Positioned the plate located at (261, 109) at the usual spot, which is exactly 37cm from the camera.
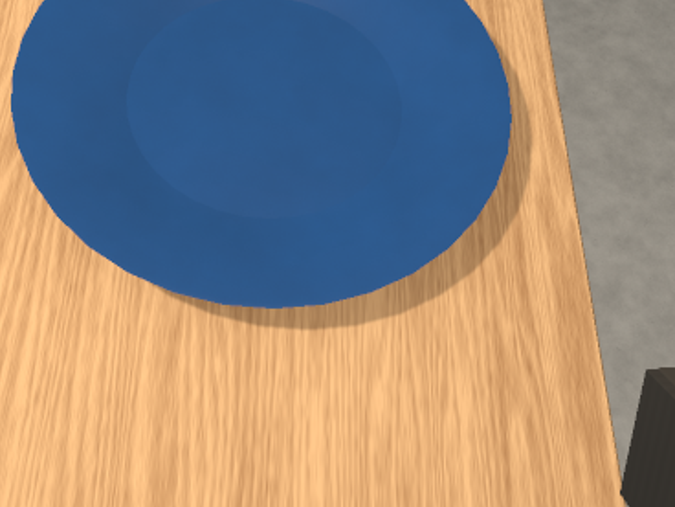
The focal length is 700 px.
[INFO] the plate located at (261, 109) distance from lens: 37cm
